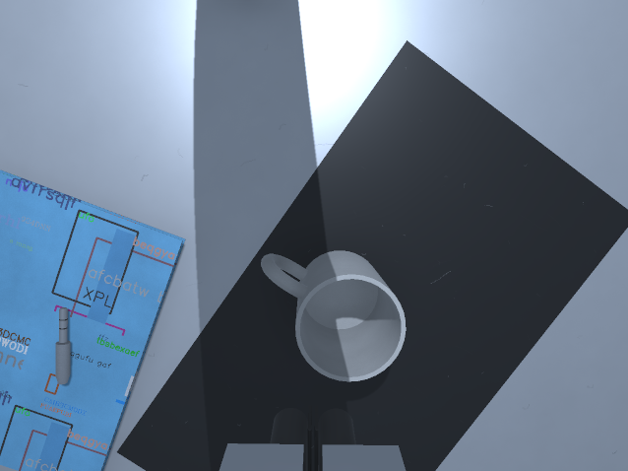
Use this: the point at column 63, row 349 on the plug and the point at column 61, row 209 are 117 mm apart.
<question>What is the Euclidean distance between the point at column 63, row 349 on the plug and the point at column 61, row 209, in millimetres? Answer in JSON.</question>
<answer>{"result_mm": 117}</answer>
